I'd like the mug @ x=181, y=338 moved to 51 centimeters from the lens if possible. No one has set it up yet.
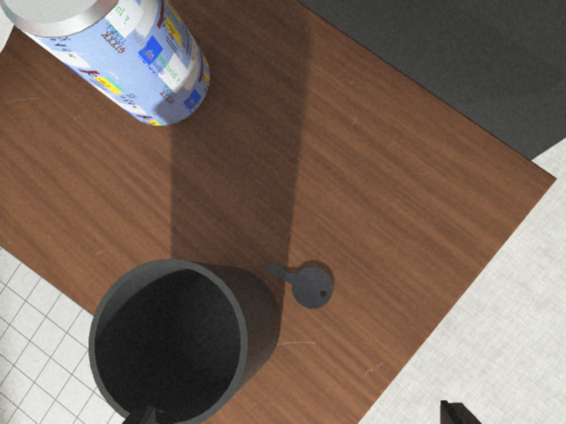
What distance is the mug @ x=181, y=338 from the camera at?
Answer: 28.1 centimeters
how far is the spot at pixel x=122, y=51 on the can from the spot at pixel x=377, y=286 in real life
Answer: 19.3 centimeters
